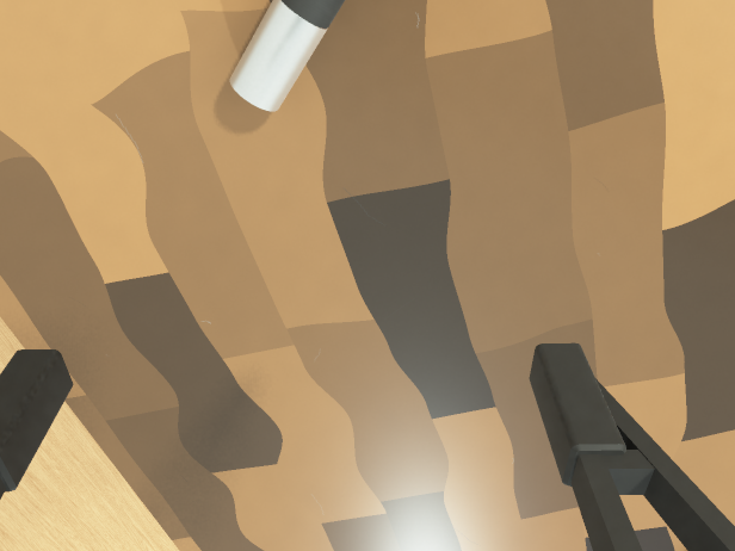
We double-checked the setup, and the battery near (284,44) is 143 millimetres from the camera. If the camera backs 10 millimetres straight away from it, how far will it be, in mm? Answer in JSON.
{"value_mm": 153}

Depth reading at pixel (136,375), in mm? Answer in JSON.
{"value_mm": 224}

